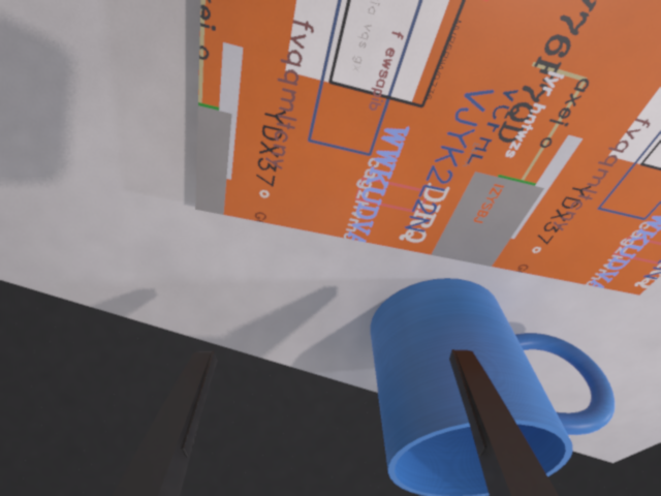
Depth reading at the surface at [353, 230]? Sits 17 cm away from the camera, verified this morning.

17 cm.

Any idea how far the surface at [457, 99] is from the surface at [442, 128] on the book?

Straight line: 1.1 cm.

